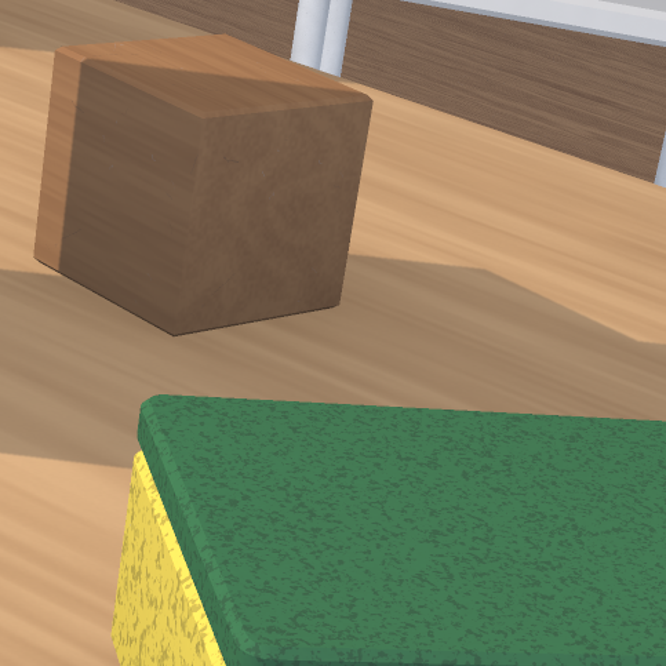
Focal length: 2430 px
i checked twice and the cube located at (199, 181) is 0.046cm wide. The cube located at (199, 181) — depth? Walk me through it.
0.046cm can't be right, so I'll go by the picture.
True size ≈ 5.6 cm
Endpoints: (43, 169), (356, 201)
Apparent size = √((356 - 43)² + (201 - 169)²) = 315 px
Depth = focal length · true size / apparent size = 2430 · 5.6 / 315 = 43.2 cm
